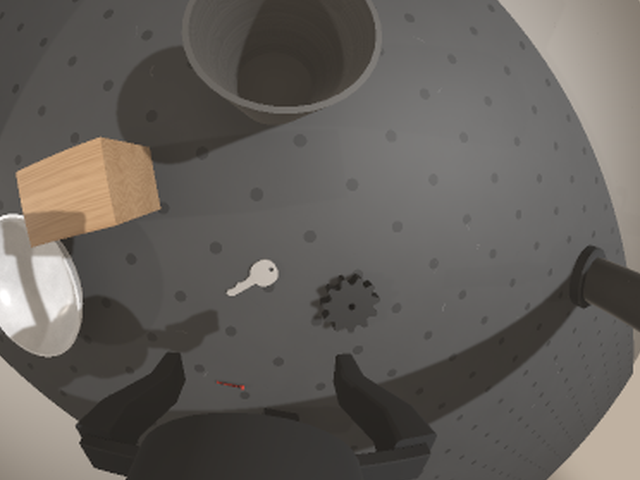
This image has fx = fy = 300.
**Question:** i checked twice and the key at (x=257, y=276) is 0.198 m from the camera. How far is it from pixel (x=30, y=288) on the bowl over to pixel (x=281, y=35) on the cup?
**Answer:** 0.269 m

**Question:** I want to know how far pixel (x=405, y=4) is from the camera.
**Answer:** 0.178 m

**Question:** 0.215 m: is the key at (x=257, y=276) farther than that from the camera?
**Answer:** no

